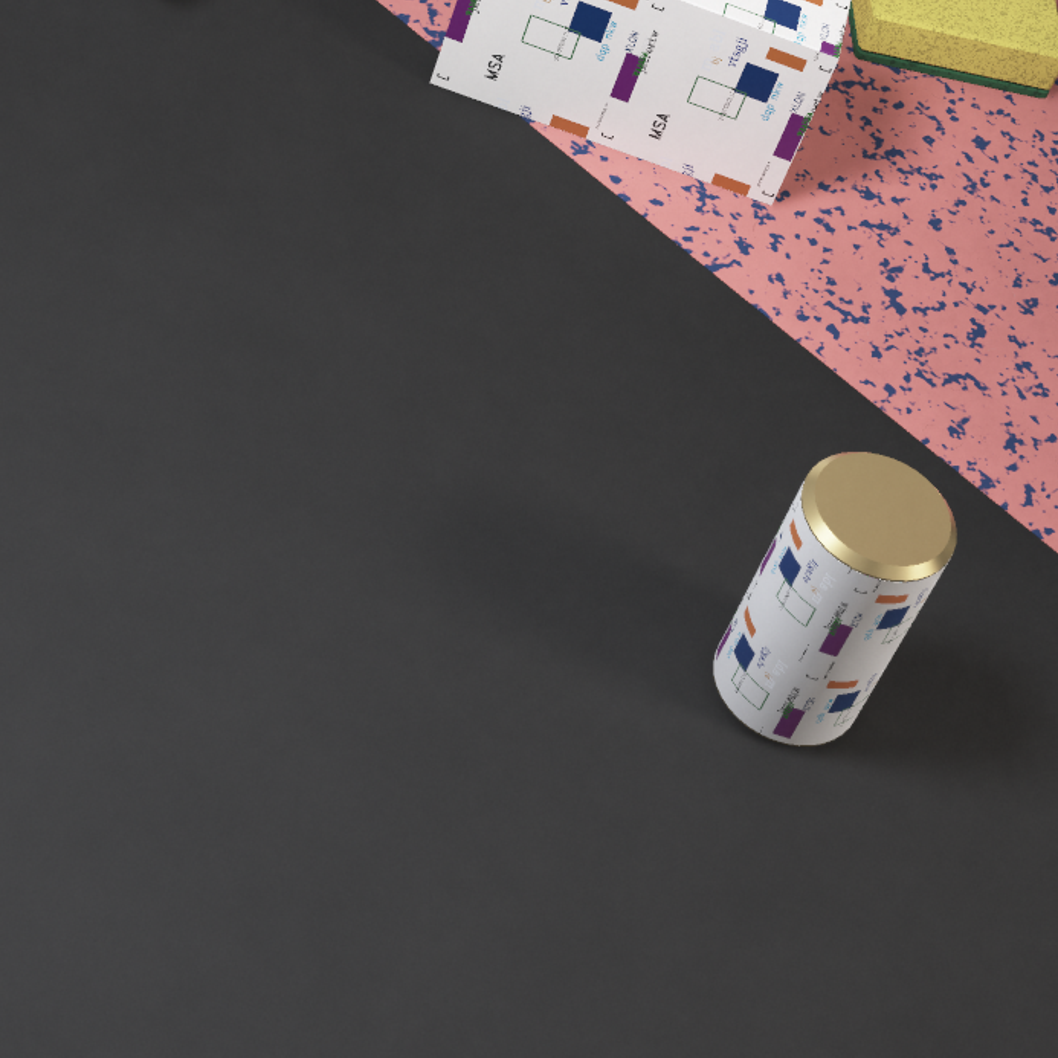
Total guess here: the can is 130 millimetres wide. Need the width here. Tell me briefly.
About 64 millimetres.
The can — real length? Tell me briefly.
Approximately 132 millimetres.
